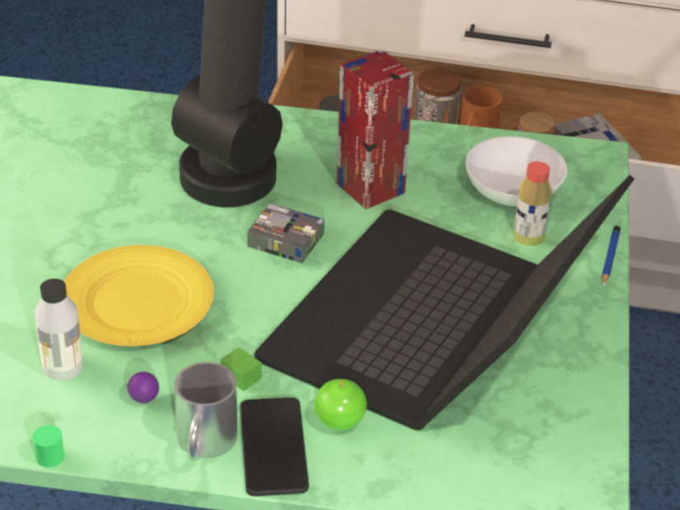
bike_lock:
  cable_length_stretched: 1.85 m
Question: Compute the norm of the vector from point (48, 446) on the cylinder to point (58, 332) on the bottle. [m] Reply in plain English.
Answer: Straight-line distance, point (48, 446) on the cylinder to point (58, 332) on the bottle: 0.15 m.

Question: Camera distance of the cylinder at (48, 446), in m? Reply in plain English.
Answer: The distance between the lens and the cylinder at (48, 446) is 1.69 m.

